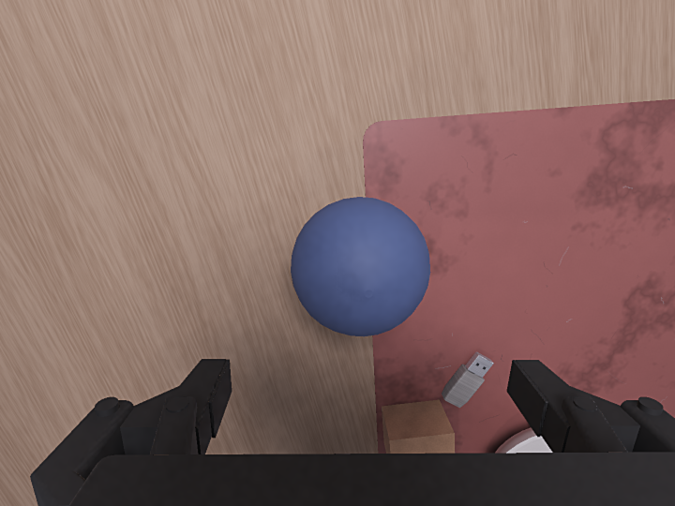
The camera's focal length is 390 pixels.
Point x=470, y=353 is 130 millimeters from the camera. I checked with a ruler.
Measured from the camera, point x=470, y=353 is 130 millimeters away.
